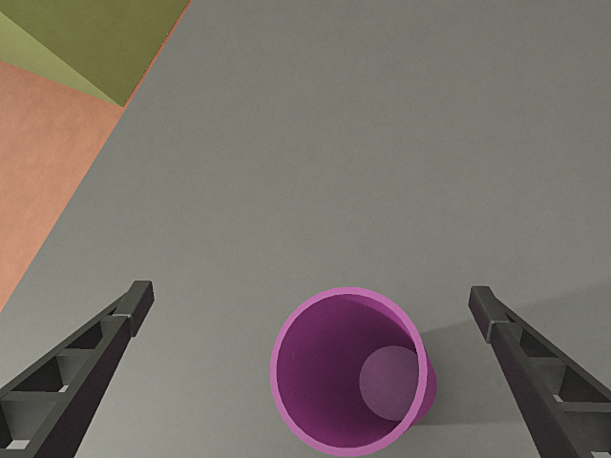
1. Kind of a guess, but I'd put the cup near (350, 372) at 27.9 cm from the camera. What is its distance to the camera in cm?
28.2
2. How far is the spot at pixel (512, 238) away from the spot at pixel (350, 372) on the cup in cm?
12.1
